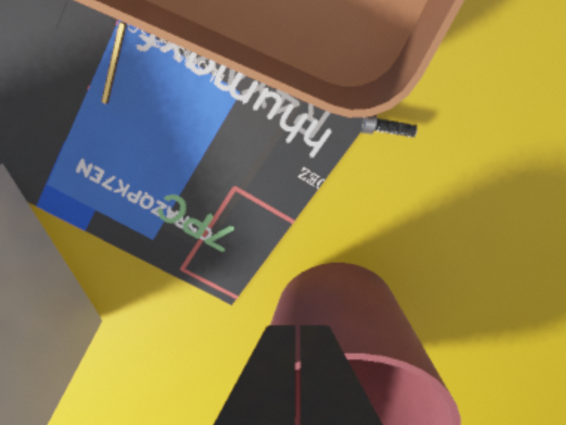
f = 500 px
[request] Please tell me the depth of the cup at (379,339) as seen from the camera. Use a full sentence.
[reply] Measured from the camera, the cup at (379,339) is 19 centimetres away.
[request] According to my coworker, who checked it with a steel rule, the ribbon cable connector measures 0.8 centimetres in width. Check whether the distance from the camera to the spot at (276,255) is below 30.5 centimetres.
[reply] yes
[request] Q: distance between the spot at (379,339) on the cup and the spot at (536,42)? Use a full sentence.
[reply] From the spot at (379,339) on the cup to the spot at (536,42) it is 13.5 centimetres.
